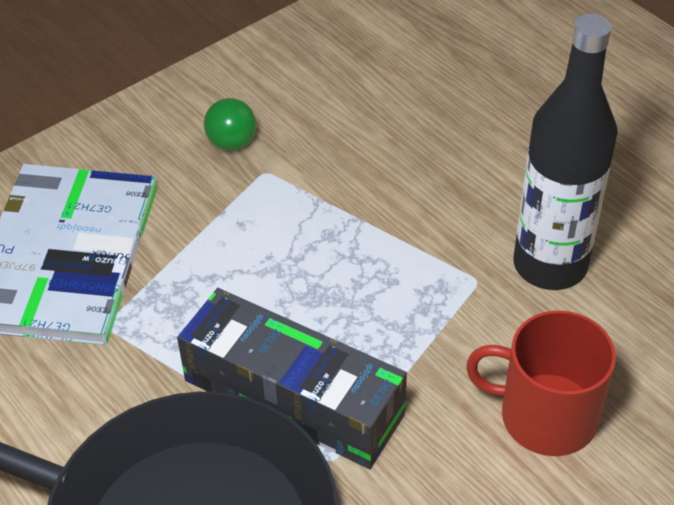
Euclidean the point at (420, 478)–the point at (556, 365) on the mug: 17 centimeters
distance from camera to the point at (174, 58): 253 centimeters
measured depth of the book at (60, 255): 124 centimeters
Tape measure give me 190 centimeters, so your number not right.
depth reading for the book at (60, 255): 190 centimeters
